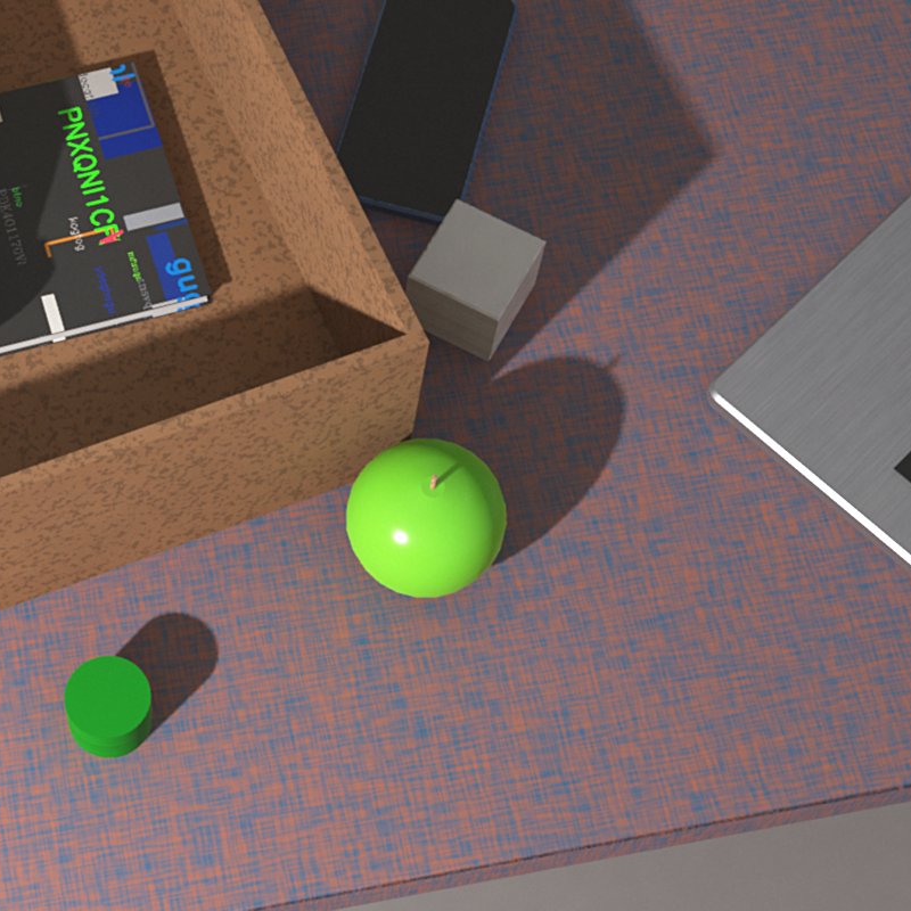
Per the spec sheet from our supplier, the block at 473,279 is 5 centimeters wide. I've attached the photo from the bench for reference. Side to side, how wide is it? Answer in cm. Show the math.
Physical span = 5.0 cm (given)
There's nothing to calculate: the width is 5.0 cm.
